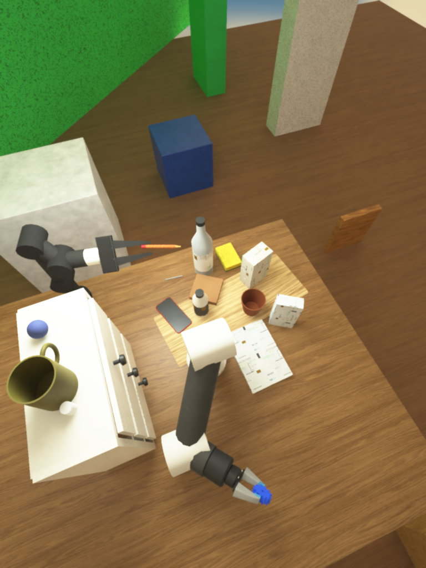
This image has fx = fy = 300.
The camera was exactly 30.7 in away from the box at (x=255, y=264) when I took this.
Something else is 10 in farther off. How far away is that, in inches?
40.7 in
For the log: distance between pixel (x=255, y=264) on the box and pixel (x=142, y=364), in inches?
15.6 in
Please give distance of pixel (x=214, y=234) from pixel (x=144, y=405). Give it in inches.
51.1 in
